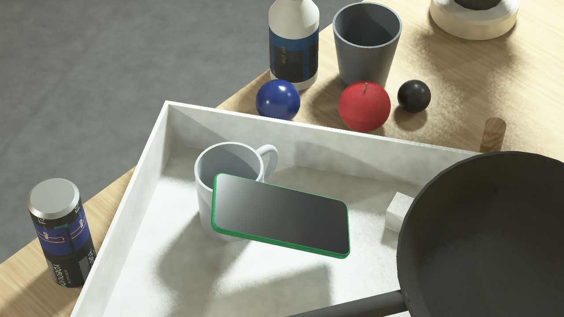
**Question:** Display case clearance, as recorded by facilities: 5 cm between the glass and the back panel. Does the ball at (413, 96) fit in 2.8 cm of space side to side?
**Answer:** nope

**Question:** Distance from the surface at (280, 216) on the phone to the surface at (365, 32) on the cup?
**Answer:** Estimated: 34.8 cm.

